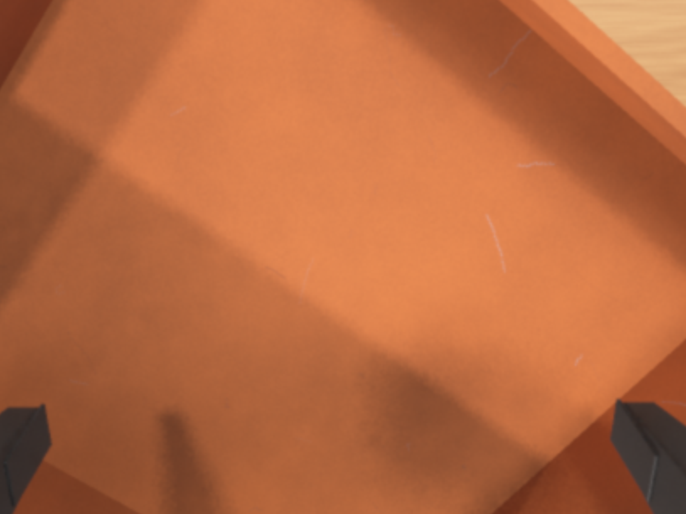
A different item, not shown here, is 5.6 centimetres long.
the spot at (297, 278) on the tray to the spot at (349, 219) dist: 2.1 centimetres
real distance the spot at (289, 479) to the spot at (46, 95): 12.2 centimetres
